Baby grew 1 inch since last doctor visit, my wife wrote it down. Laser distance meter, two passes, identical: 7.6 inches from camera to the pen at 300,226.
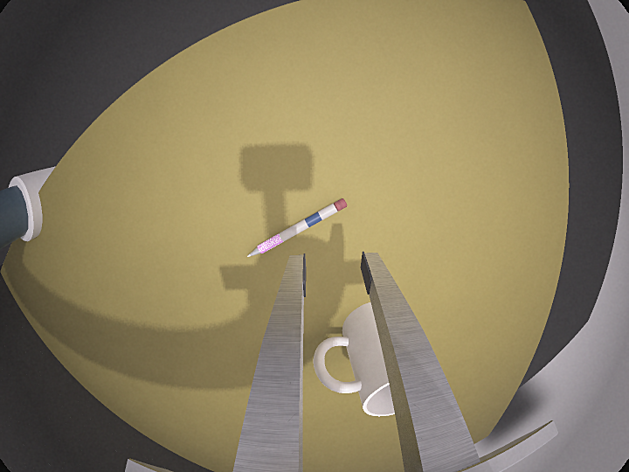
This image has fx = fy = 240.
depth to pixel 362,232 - 8.2 inches
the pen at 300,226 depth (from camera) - 7.6 inches
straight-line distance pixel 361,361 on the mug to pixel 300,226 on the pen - 5 inches
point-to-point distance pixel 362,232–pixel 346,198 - 1.3 inches
